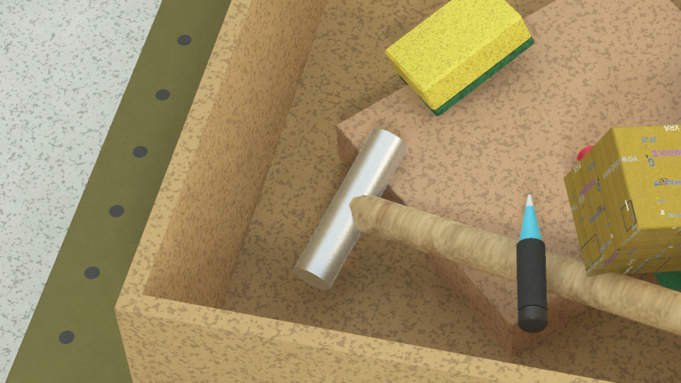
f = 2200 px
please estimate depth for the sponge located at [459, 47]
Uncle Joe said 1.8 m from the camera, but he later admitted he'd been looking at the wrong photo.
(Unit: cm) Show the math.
Physical span ≈ 6.0 cm
Edge pixels: (434, 13), (485, 80)
Apparent span = sqrt((485 - 434)^2 + (80 - 13)^2) = 84 px
Depth = focal length * physical span / apparent span = 2200 * 6.0 / 84 = 157.1 cm
